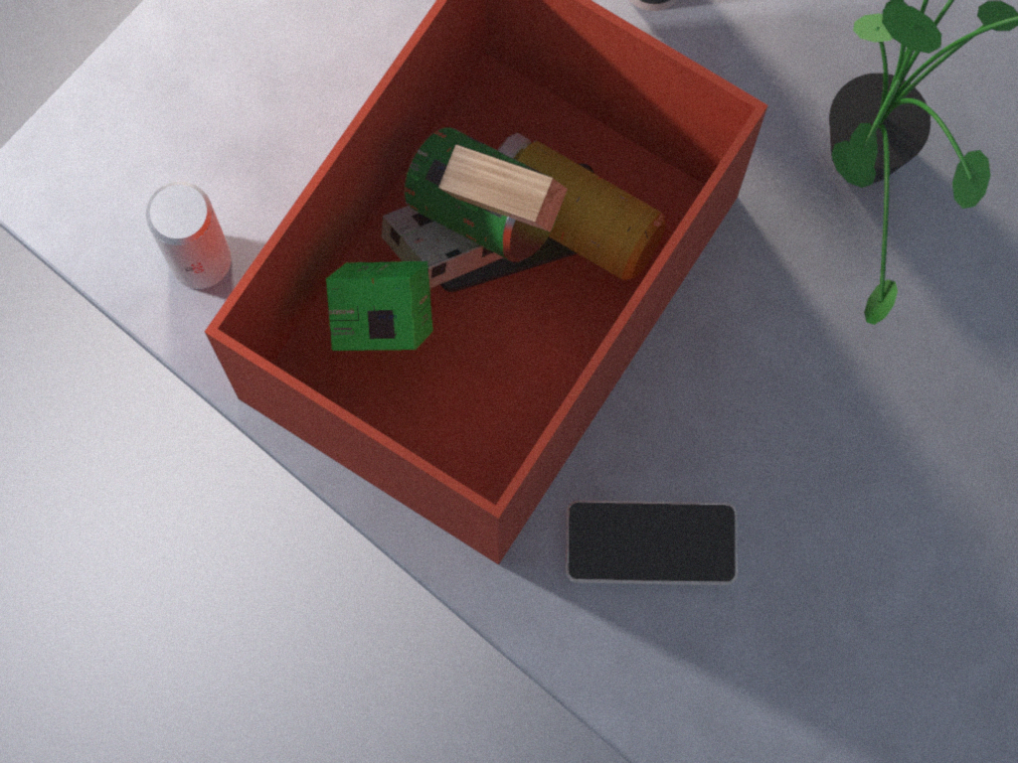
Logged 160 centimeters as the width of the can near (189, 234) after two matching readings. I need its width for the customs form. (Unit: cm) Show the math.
160 centimeters can't be right, so I'll go by the picture.
Depth ≈ 174.8 cm
Edge pixels: (160, 249), (217, 220)
Apparent size = √((217 - 160)² + (249 - 220)²) = 64 px
Focal length ≈ 2190 px
Physical size = depth × apparent size / focal length = 174.8 × 64 / 2190 = 5.1 cm
